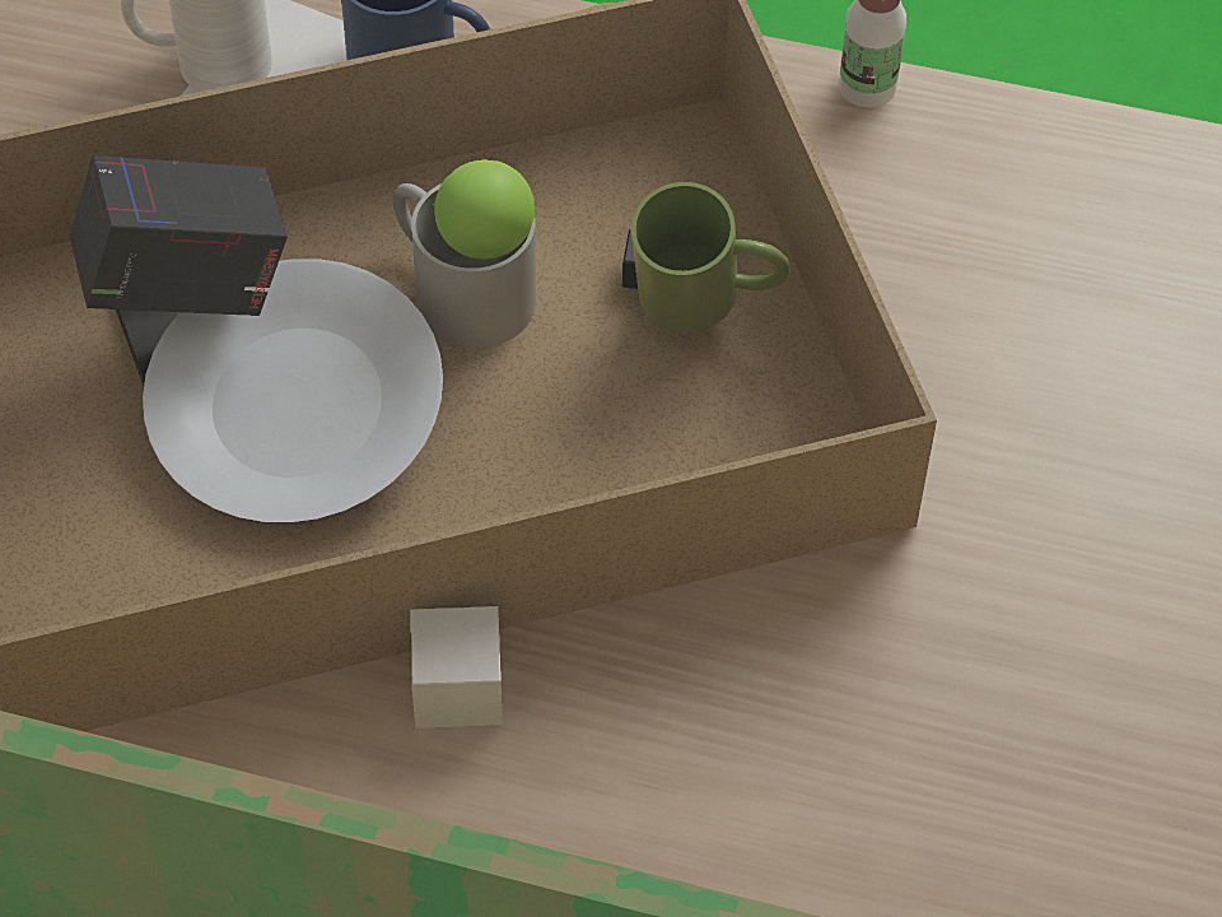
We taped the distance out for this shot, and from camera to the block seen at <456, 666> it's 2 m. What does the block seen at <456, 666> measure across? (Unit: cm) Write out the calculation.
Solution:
Depth = 200.0 cm, as given
Edges: (412, 668), (500, 665)
Size in the image = √((500 − 412)² + (668 − 665)²) = 88 px
Focal length ≈ 2730 px
Physical size = depth × size in the image / focal length = 200.0 × 88 / 2730 = 6.4 cm
